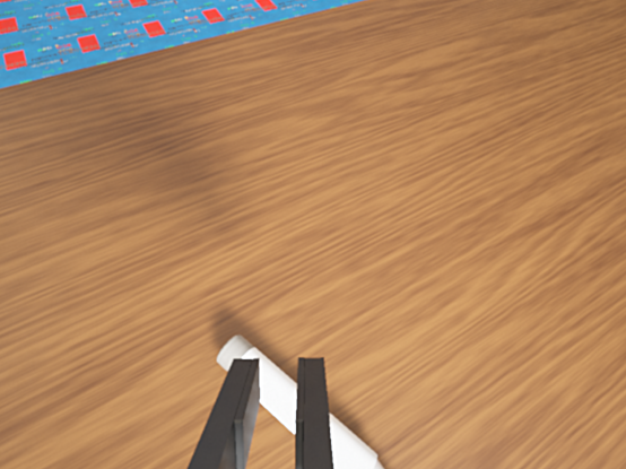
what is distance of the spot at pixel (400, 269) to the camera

23.2 cm

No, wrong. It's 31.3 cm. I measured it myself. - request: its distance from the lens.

31.3 cm

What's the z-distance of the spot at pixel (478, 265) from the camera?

31.9 cm

